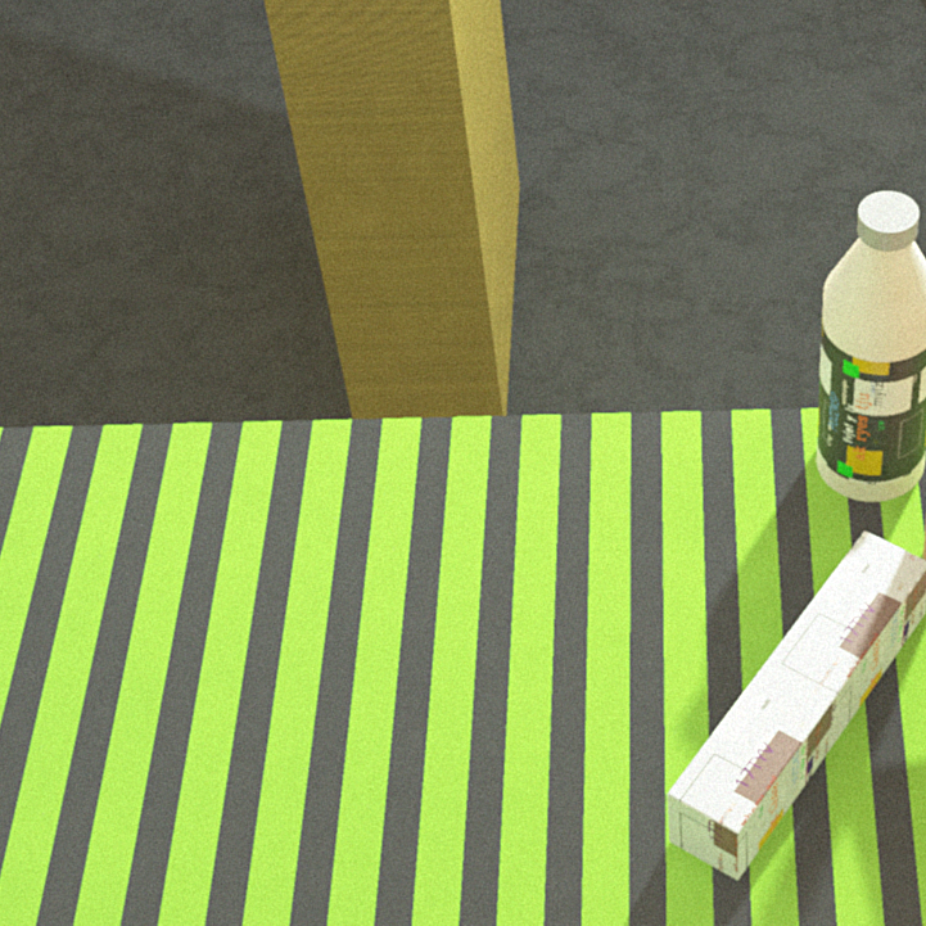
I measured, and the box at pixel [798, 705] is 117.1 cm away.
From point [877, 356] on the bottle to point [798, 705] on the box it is 21.6 cm.
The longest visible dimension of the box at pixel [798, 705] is 22.5 cm.
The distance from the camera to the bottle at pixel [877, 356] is 123.4 cm.
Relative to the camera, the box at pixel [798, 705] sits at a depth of 117.1 cm.
